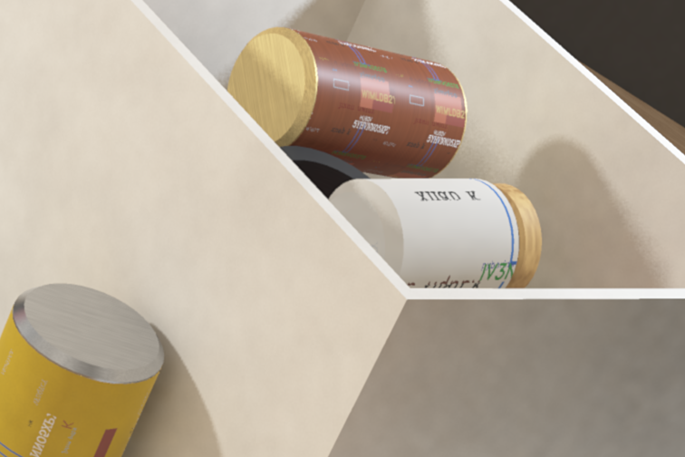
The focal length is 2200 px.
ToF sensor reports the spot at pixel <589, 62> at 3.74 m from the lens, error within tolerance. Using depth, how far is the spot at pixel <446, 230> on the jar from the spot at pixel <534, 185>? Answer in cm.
Roughly 21.9 cm
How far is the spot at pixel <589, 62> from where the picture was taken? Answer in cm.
374 cm
